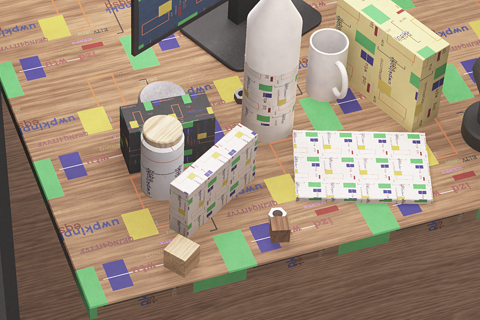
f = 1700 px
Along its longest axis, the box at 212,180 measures 0.19 m.
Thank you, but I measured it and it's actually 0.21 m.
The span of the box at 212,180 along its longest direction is 0.21 m.
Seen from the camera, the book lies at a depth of 3.07 m.
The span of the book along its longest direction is 0.25 m.
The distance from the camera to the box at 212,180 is 2.93 m.
